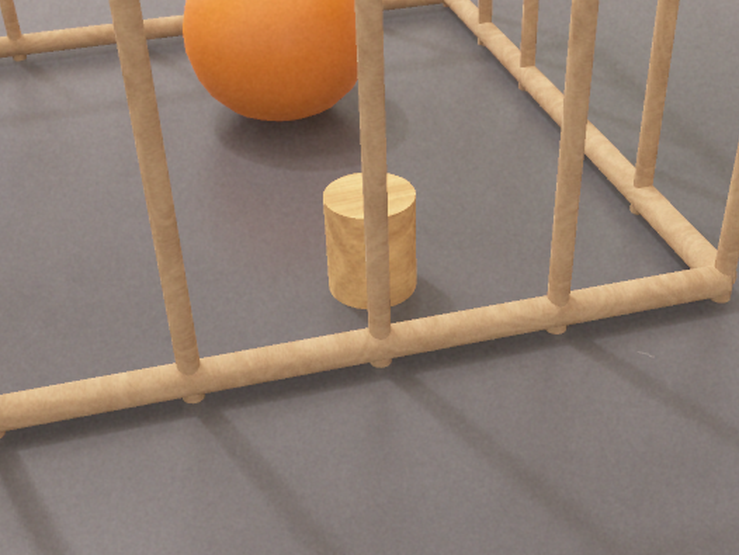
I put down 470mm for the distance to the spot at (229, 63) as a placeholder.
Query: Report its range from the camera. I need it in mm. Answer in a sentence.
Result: The depth of the spot at (229, 63) is 366 millimeters.
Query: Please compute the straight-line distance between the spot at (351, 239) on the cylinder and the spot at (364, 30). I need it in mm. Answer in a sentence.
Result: As the crow flies, the spot at (351, 239) on the cylinder to the spot at (364, 30) is 77 millimeters.
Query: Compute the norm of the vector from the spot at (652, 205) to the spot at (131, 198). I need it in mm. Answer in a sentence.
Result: A string stretched from the spot at (652, 205) to the spot at (131, 198) would measure 176 millimeters.
